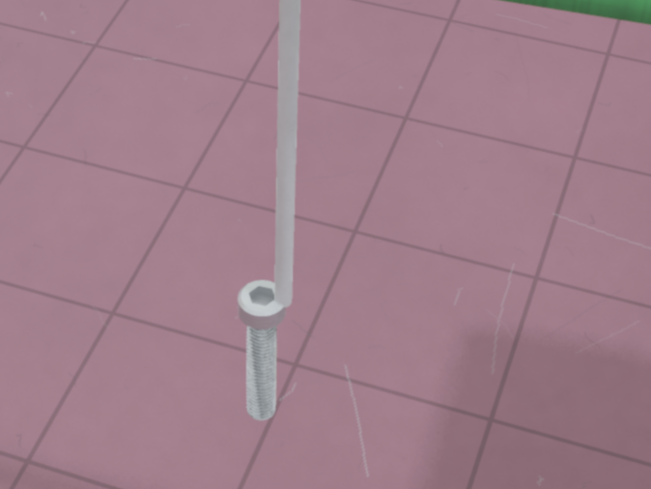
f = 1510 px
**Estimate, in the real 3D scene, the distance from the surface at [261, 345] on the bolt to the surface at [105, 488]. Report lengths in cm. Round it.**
11 centimetres

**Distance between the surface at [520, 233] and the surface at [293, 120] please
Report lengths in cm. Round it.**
21 centimetres

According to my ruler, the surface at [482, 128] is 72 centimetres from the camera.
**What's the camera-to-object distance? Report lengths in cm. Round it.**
72 centimetres

